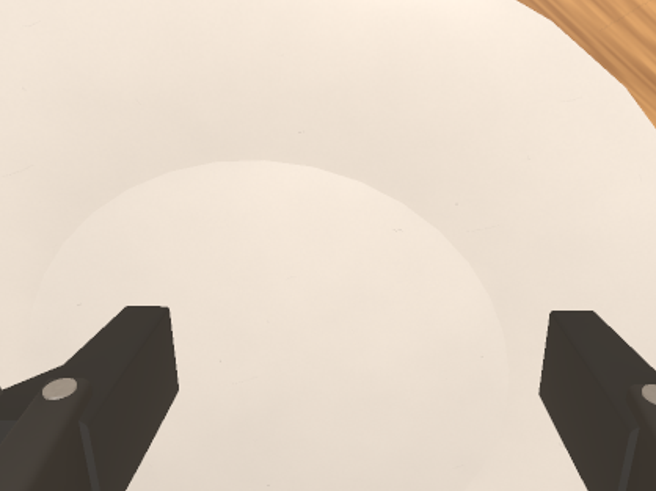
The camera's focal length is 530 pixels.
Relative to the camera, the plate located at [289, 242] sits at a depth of 14.8 cm.
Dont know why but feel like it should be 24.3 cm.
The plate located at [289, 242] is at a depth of 14.8 cm.
